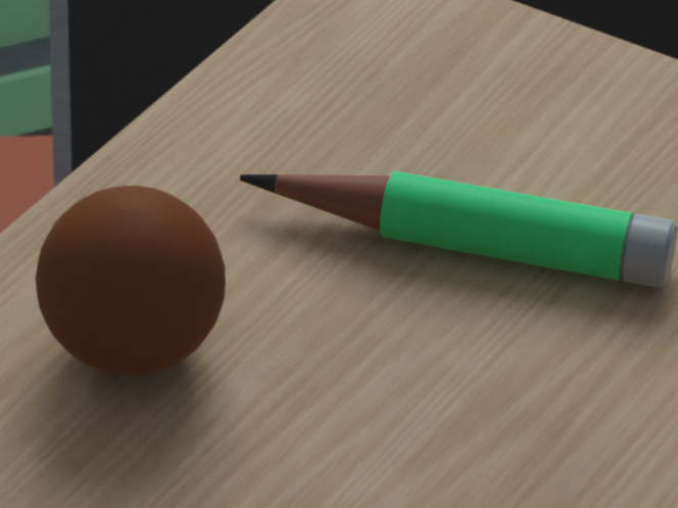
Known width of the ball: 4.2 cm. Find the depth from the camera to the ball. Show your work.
Real size = 4.2 cm (from the question)
Edge pixels: (36, 281), (225, 281)
Size in the image = 225 - 36 = 189 px
Focal length ≈ 2680 px
Distance from the camera = focal length · real size / size in the image = 2680 · 4.2 / 189 = 59.6 cm
